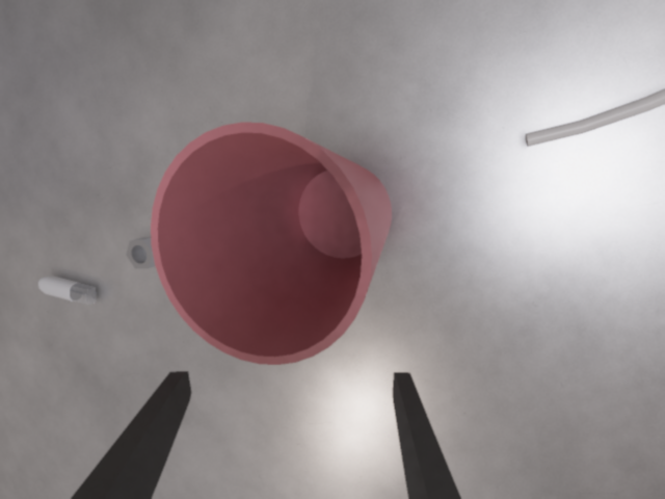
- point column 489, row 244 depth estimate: 20 cm
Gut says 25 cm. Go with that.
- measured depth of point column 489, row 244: 20 cm
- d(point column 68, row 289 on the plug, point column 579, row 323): 33 cm
